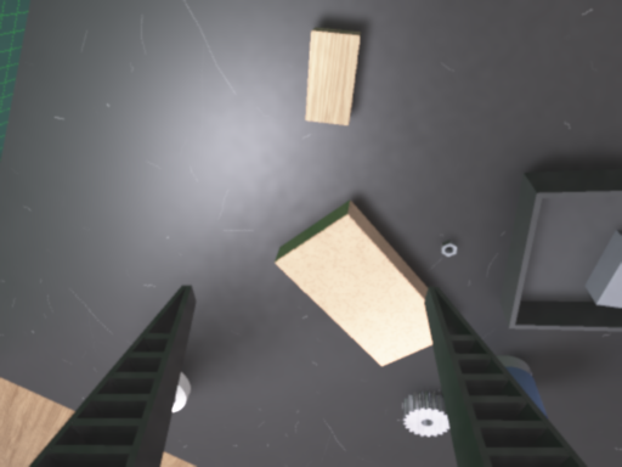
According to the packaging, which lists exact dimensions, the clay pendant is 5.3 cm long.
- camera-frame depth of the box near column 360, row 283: 40.5 cm
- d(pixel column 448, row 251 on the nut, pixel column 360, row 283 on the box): 9 cm
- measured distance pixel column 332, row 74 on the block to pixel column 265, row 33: 6.2 cm
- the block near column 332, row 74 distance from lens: 31.2 cm
